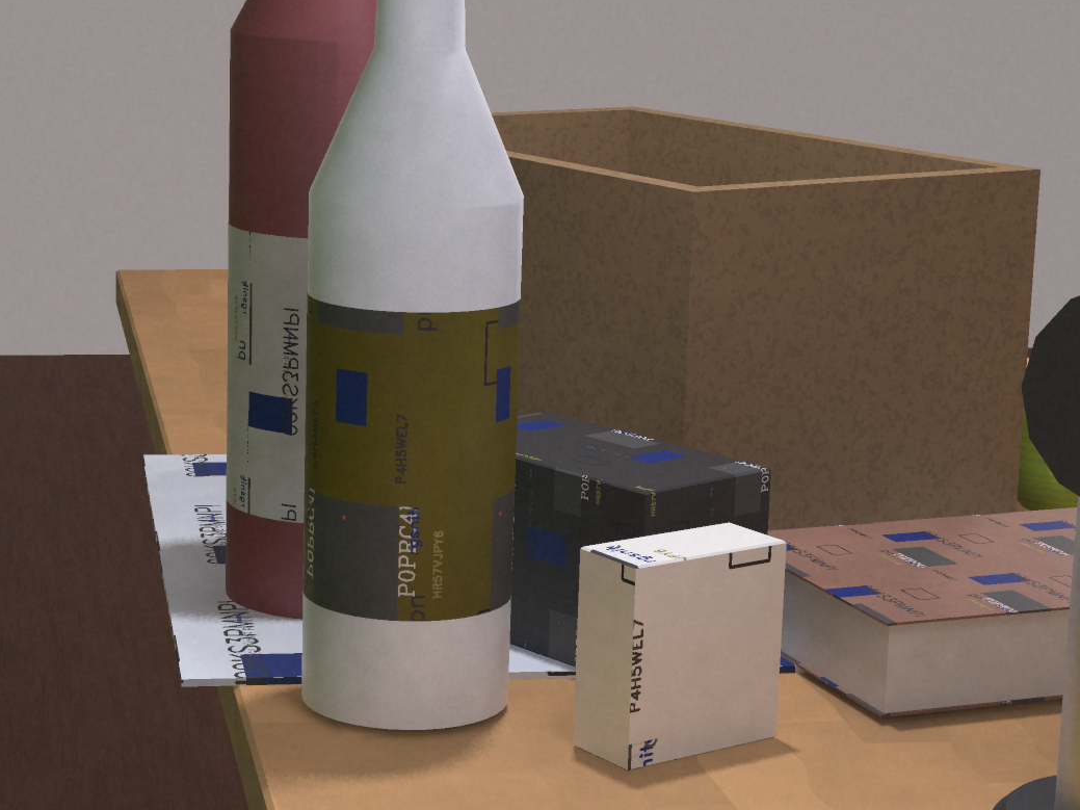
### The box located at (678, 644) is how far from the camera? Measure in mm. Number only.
907

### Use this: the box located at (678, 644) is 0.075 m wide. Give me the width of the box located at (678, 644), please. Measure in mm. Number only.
75

